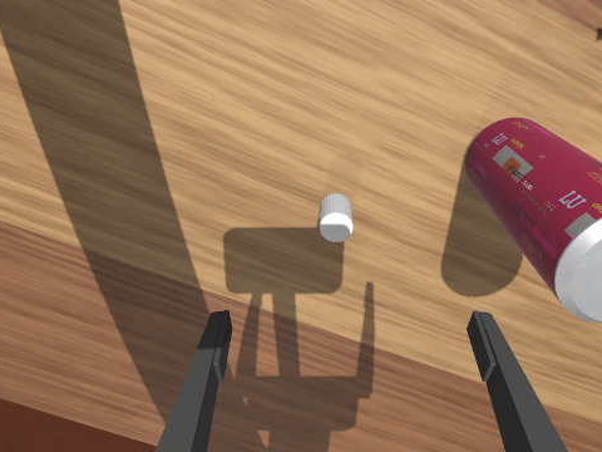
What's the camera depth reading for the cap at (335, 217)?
approx. 10.5 inches
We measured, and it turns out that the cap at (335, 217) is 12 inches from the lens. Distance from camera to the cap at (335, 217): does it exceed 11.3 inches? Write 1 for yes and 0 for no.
1
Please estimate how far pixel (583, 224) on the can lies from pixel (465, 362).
approx. 10.5 inches
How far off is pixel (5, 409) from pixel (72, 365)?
approx. 74.9 inches
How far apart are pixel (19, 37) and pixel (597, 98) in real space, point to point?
approx. 15.3 inches
